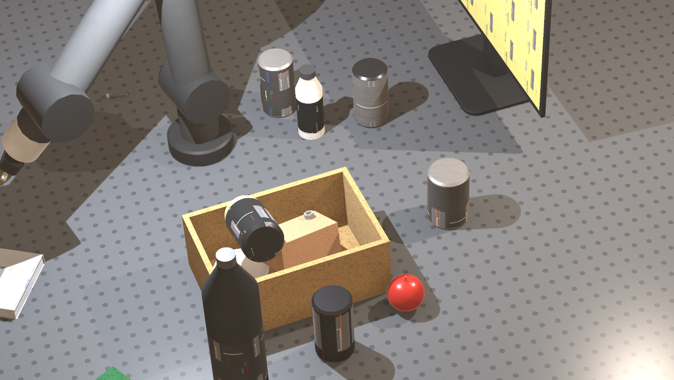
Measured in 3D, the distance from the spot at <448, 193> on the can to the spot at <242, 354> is 0.52 metres.
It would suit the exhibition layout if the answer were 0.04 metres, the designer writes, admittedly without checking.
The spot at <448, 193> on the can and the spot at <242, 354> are 0.52 metres apart.
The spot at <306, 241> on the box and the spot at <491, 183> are 0.41 metres apart.
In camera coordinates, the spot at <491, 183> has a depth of 3.03 metres.
